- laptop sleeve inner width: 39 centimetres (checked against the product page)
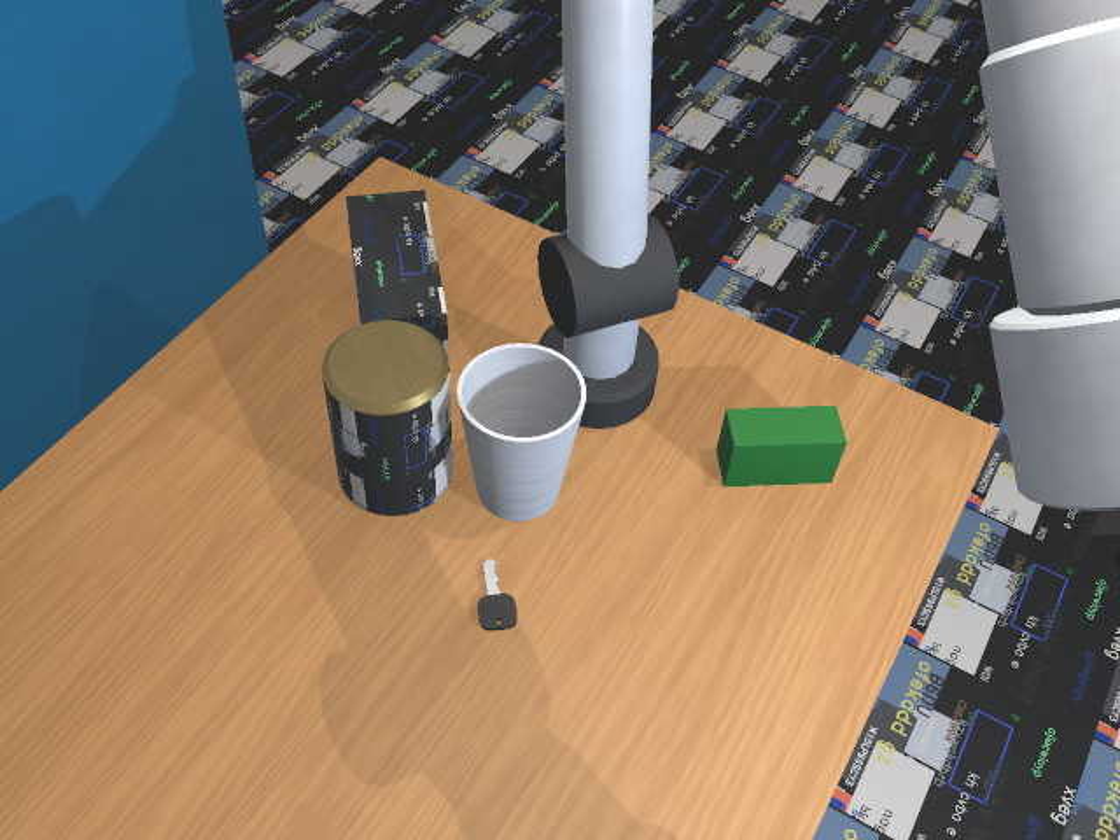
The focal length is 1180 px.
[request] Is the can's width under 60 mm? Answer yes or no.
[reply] no
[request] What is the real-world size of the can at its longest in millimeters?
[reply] The span of the can along its longest direction is 124 mm.
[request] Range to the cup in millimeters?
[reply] Seen from the camera, the cup lies at a depth of 758 mm.
